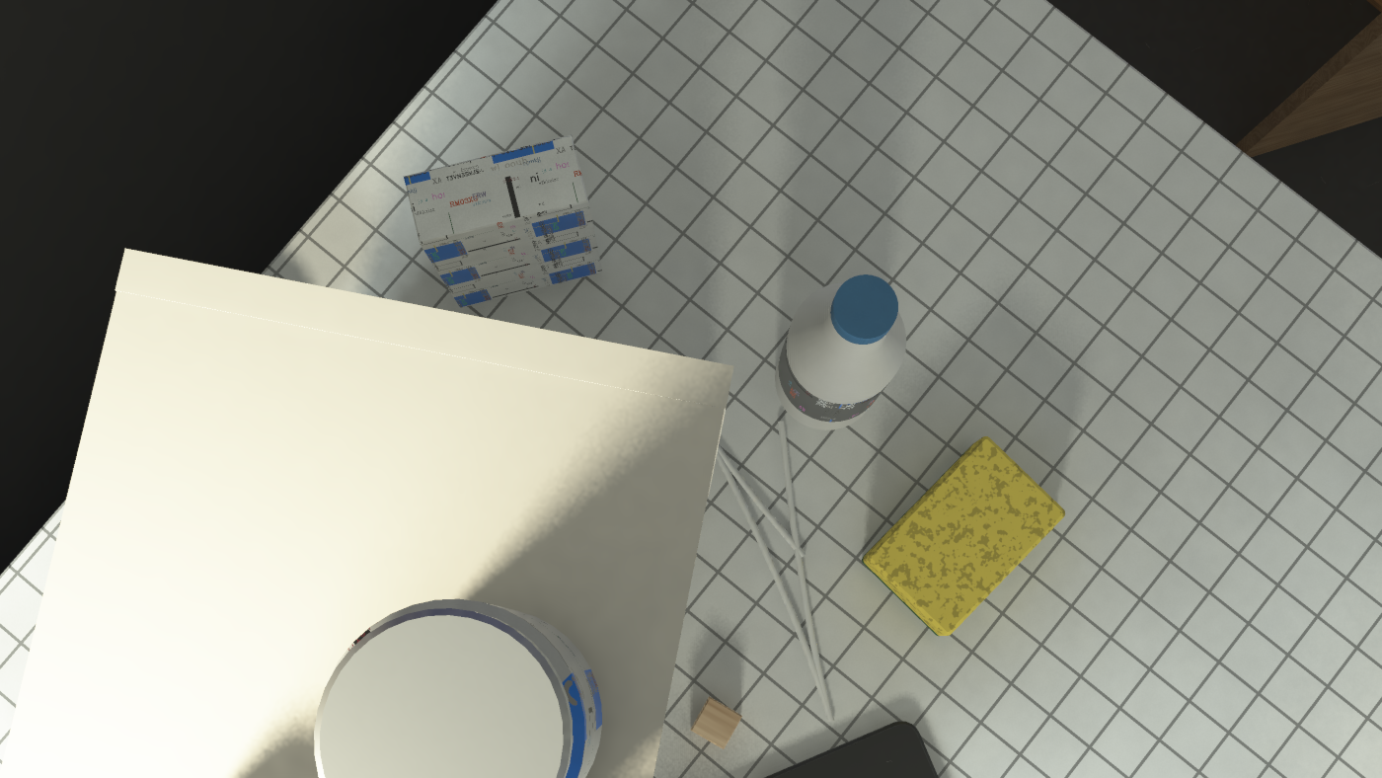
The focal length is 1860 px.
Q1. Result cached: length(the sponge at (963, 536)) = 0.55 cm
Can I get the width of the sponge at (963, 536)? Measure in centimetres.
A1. 6.4 cm

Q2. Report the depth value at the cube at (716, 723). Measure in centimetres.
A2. 103.6 cm

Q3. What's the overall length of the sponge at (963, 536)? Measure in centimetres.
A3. 0.55 cm can't be right. It looks like about 10 cm.

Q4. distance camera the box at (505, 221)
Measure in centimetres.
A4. 91.9 cm

